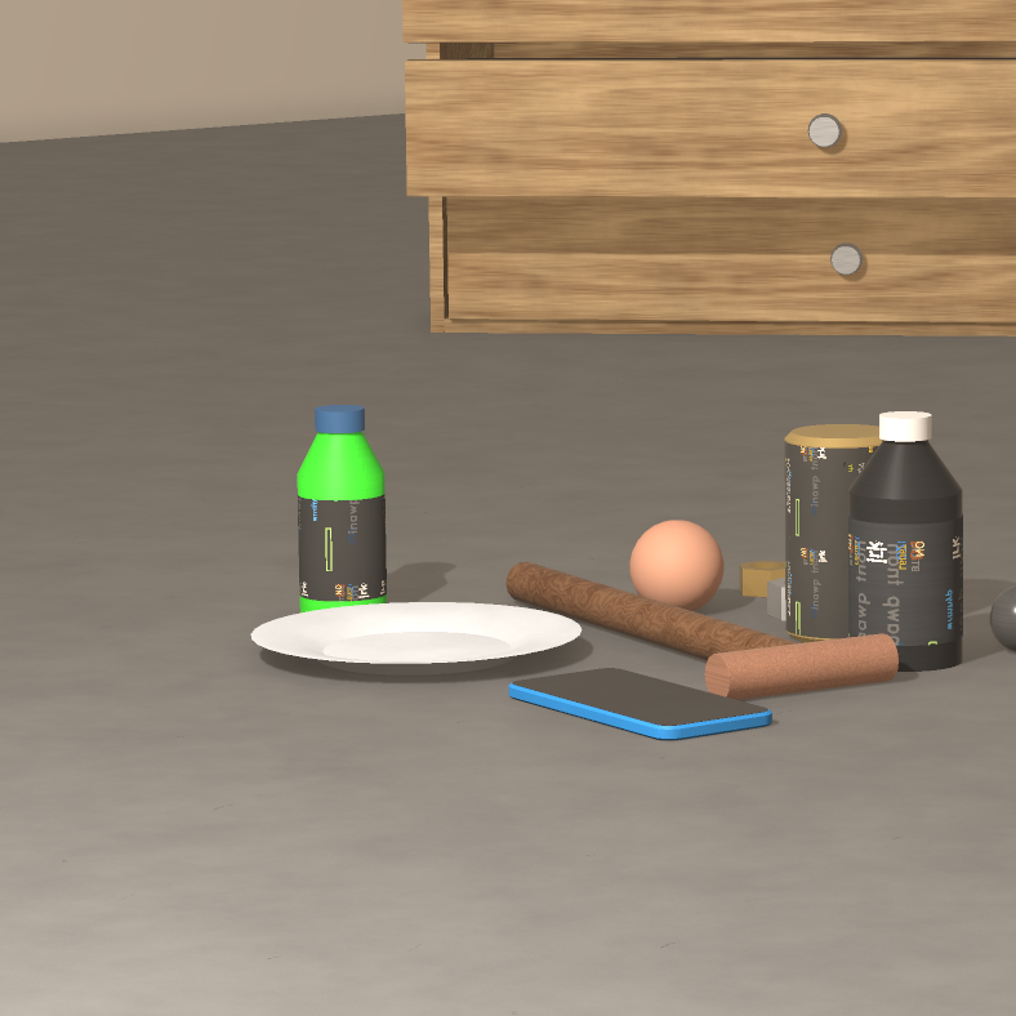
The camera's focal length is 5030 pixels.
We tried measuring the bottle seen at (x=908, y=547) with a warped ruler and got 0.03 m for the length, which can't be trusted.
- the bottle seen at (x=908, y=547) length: 0.15 m.
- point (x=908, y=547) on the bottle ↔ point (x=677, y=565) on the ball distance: 0.21 m.
